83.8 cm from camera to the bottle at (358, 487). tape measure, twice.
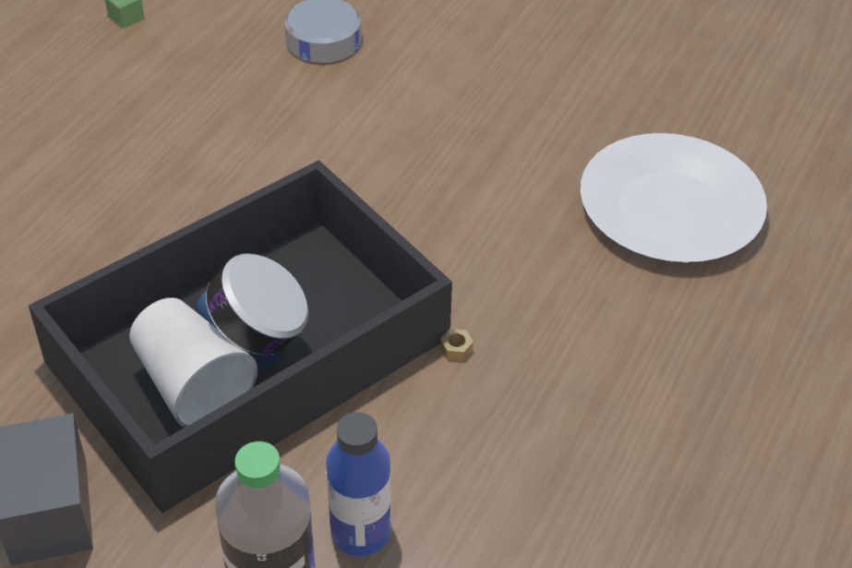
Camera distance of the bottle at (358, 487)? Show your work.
Distance from the camera = 83.8 cm (from the question)
No estimate is needed, so the answer is 83.8 cm.
